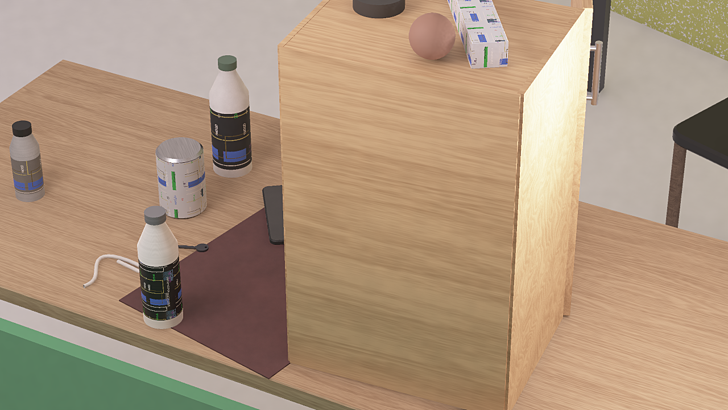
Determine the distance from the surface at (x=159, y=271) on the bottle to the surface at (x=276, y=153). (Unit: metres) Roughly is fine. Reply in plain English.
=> A string stretched from the surface at (x=159, y=271) on the bottle to the surface at (x=276, y=153) would measure 0.5 m.
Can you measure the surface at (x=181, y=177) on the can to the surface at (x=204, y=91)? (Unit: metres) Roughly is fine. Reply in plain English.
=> Straight-line distance, the surface at (x=181, y=177) on the can to the surface at (x=204, y=91): 2.2 m.
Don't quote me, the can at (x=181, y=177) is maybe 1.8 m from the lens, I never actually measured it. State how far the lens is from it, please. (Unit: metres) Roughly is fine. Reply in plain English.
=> The distance between the lens and the can at (x=181, y=177) is 2.7 m.
